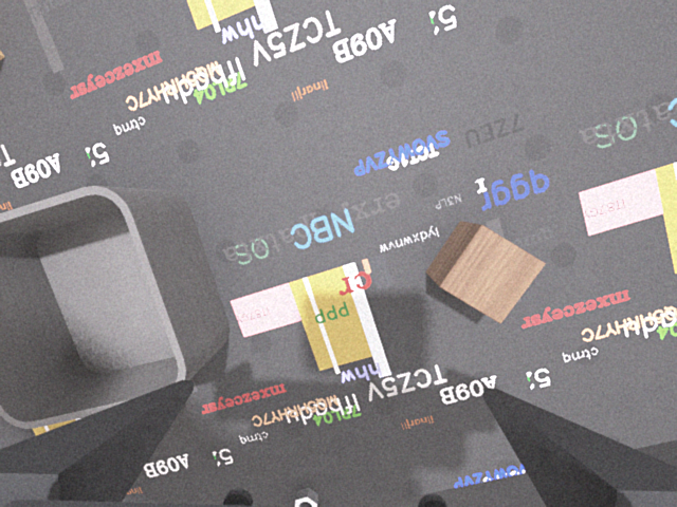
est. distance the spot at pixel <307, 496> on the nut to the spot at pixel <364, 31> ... 258 millimetres
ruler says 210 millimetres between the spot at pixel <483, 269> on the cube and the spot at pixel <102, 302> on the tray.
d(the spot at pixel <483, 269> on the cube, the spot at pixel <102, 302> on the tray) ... 210 millimetres
